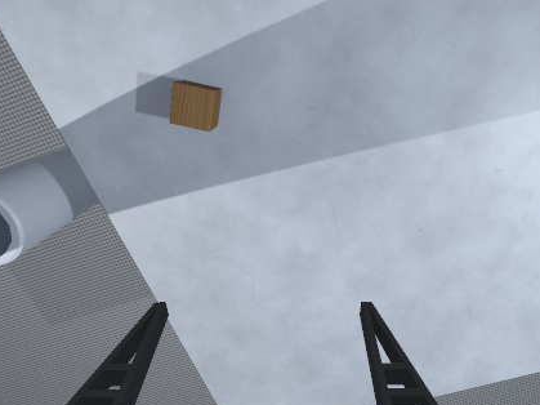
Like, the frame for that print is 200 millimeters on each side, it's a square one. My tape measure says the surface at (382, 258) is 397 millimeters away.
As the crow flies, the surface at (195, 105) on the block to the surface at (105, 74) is 99 millimeters.
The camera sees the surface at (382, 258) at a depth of 397 millimeters.
